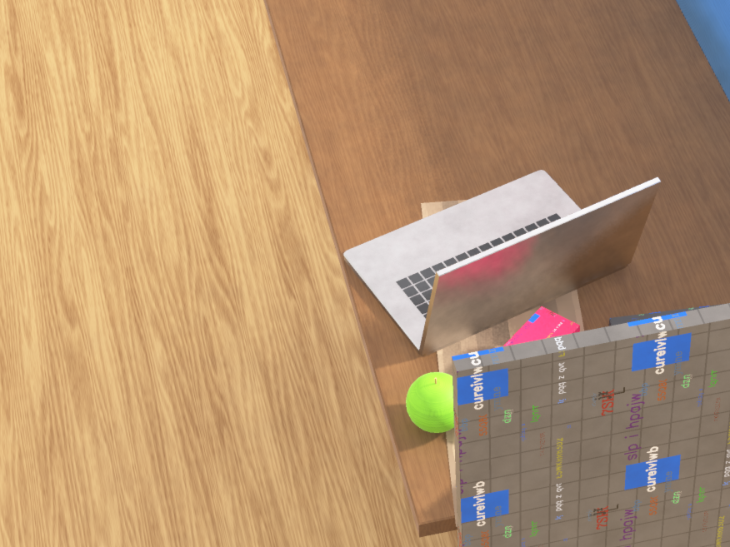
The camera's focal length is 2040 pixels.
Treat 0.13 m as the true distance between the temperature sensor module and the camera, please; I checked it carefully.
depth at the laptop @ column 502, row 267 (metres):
2.64
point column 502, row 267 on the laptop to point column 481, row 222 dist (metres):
0.28
